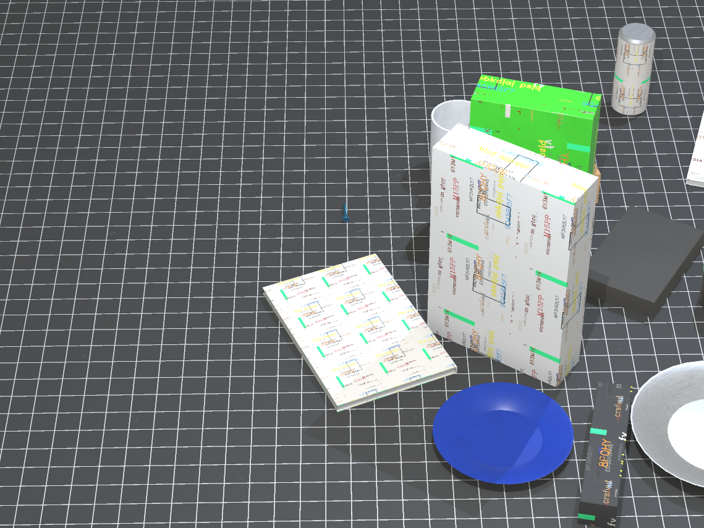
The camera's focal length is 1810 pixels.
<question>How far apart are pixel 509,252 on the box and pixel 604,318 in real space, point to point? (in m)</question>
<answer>0.24 m</answer>
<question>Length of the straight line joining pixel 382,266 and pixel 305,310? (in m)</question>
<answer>0.13 m</answer>
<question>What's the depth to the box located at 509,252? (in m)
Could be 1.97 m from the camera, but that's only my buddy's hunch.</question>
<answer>2.16 m</answer>
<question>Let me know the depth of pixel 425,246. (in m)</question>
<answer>2.45 m</answer>
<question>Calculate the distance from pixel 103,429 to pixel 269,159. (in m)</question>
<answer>0.57 m</answer>
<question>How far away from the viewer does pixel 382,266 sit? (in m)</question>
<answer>2.4 m</answer>
